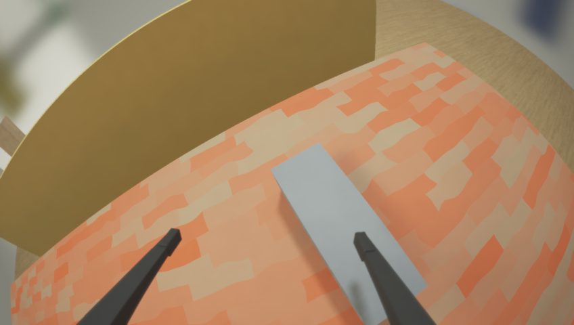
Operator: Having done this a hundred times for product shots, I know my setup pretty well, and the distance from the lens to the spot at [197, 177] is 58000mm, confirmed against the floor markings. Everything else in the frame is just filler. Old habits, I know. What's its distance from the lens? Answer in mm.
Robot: 58000mm can't be right. It looks like about 254mm.
